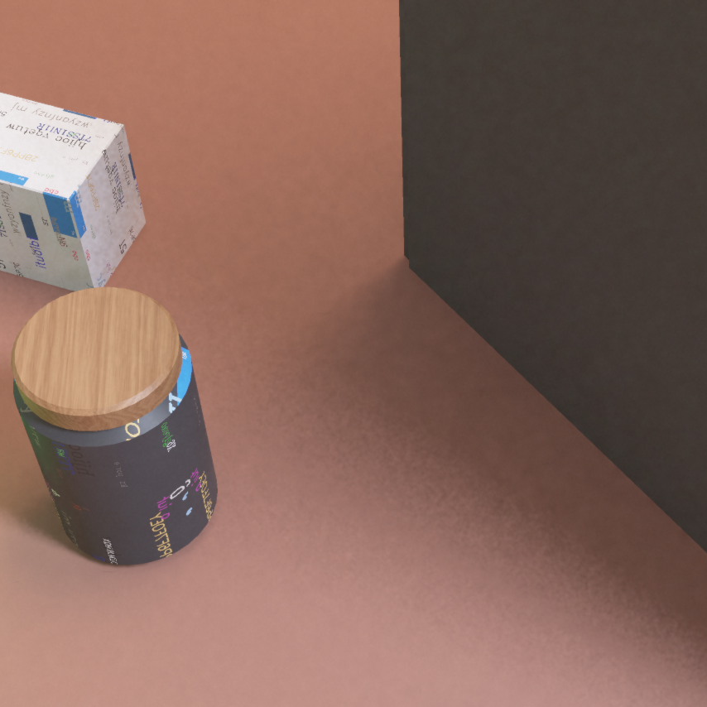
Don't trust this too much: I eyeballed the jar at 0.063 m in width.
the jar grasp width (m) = 0.075
